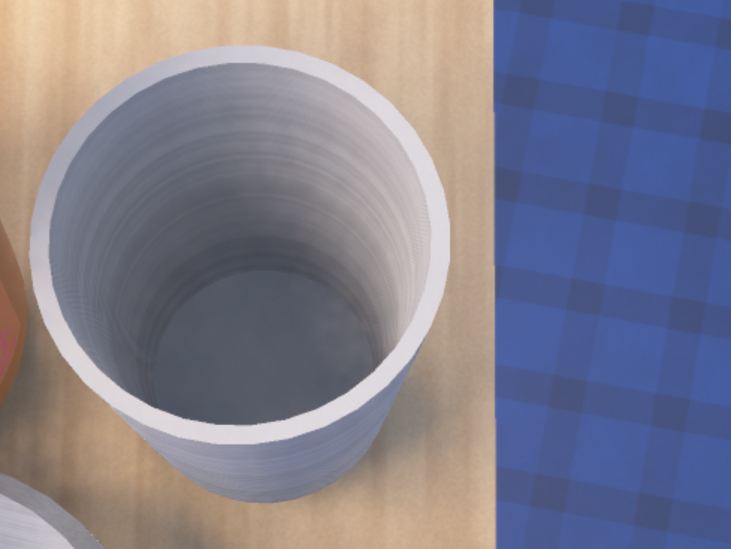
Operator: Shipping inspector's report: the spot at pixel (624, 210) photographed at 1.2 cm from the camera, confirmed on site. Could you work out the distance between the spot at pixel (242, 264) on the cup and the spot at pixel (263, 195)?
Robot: 0.027 m.
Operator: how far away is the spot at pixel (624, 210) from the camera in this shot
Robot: 1.2 cm can't be right. It looks like about 1.217 m.
